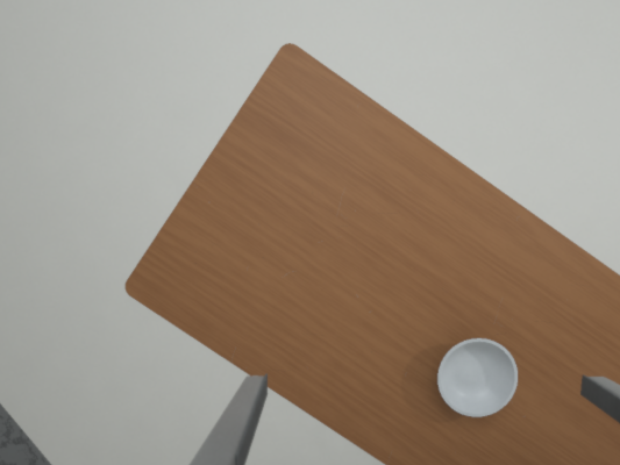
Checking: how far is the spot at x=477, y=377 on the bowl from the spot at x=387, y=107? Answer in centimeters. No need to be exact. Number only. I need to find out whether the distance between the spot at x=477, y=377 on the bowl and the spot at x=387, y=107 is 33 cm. 29
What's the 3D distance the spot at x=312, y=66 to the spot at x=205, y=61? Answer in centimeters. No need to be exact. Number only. 11
